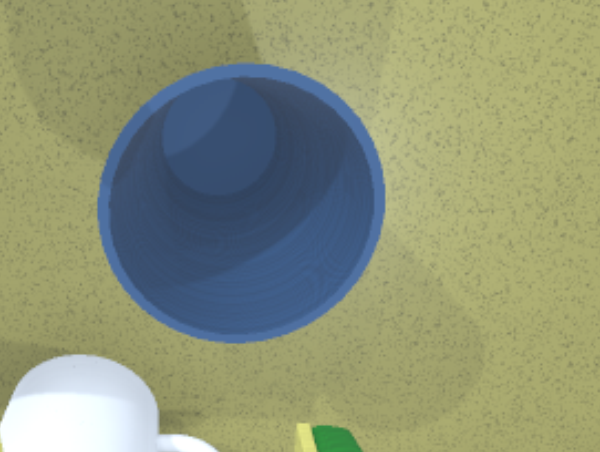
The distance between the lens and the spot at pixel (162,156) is 25.2 cm.
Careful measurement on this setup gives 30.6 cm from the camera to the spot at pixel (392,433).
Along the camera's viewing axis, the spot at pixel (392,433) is 30.6 cm out.
